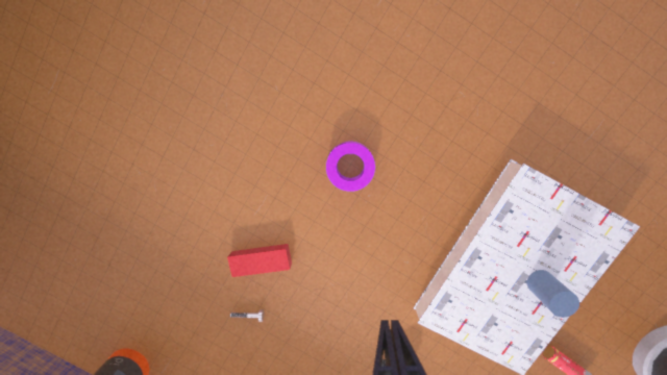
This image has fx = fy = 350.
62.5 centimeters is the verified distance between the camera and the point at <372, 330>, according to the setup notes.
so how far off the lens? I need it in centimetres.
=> The stated value is 62.5 cm.
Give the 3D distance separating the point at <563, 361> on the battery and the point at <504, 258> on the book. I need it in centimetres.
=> I get 23.1 cm.
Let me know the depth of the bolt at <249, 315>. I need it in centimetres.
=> 61.4 cm.
